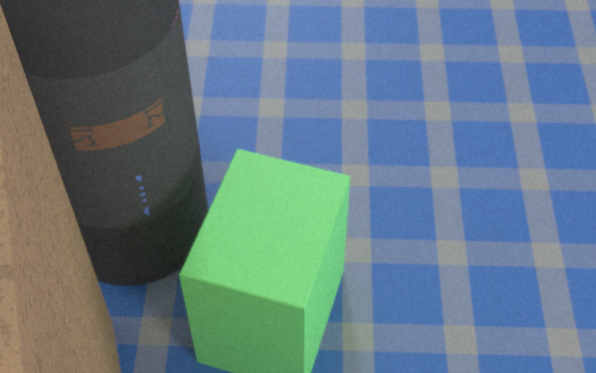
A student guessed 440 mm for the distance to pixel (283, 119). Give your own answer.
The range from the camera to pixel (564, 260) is 341 mm.
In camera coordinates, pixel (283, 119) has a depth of 386 mm.
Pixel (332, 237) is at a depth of 283 mm.
